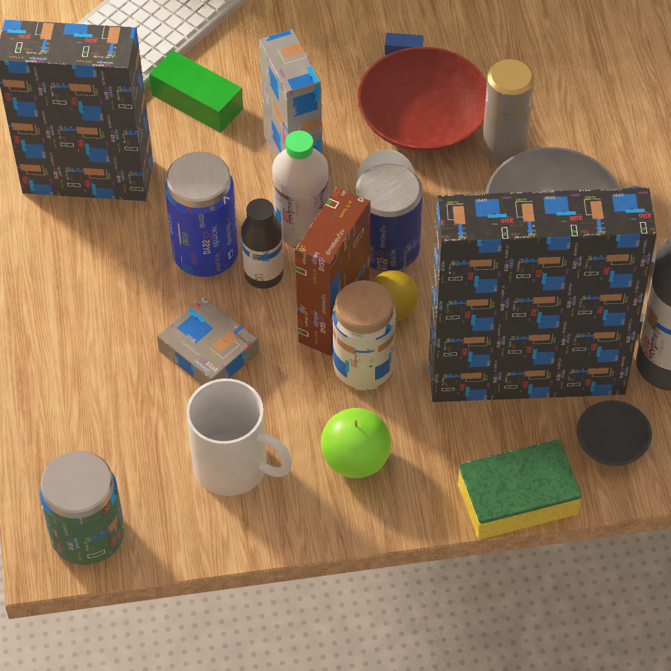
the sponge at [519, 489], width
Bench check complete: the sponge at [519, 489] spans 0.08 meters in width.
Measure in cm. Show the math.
Physical size ≈ 8.0 cm (your figure)
There's nothing to calculate: the width is 8.0 cm.
